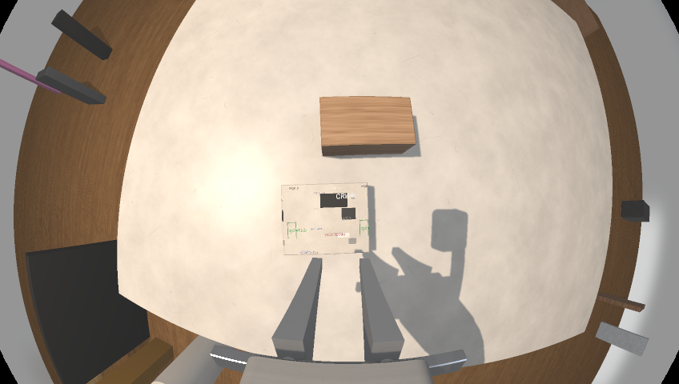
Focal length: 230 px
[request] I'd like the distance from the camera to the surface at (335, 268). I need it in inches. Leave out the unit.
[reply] 9.7
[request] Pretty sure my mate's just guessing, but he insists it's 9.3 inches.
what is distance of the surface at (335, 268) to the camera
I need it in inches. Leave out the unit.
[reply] 9.7
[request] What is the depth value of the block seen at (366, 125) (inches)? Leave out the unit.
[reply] 8.2
